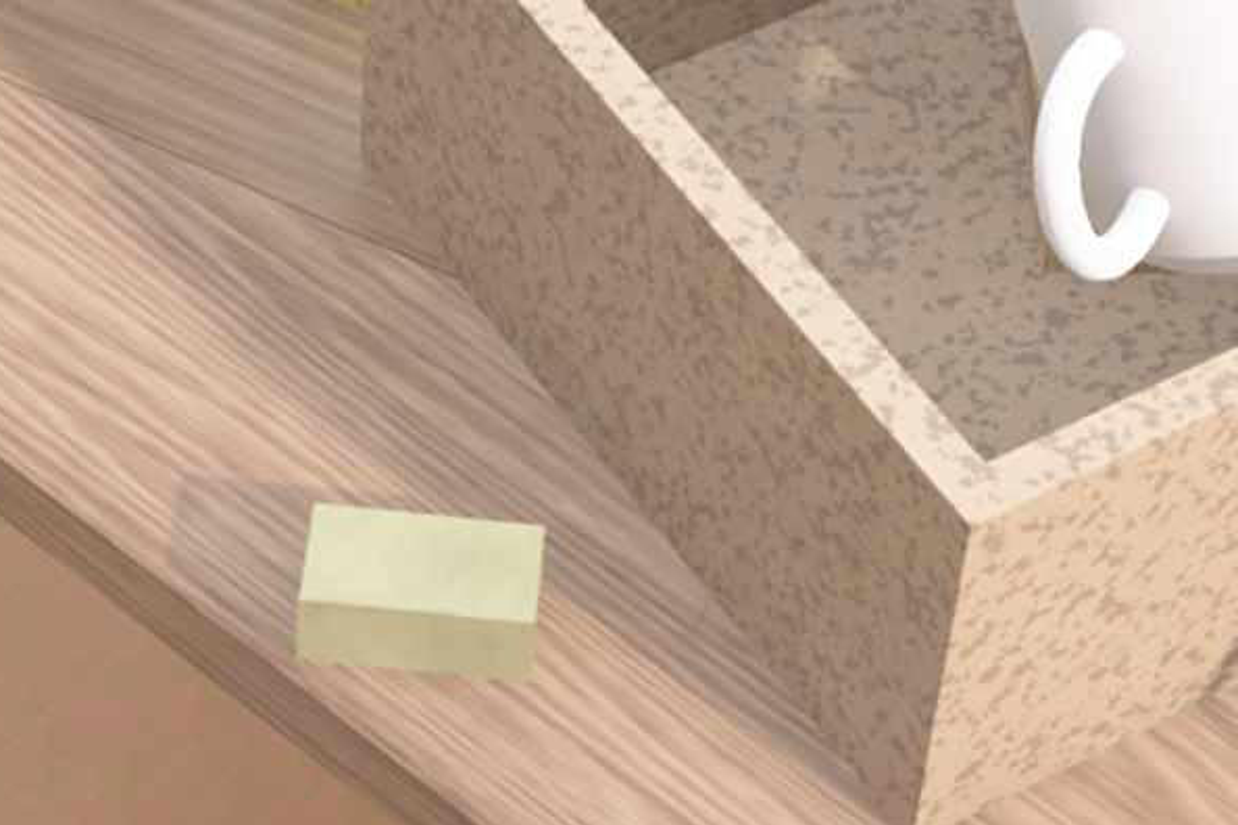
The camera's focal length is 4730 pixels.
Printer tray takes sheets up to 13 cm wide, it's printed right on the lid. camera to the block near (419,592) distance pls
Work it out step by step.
True span ~ 5.8 cm
Edges: (300, 580), (536, 604)
Apparent span = sqrt((536 - 300)**2 + (604 - 580)**2) = 237 px
Distance from the camera = focal length * true span / apparent span = 4730 * 5.8 / 237 = 115.8 cm
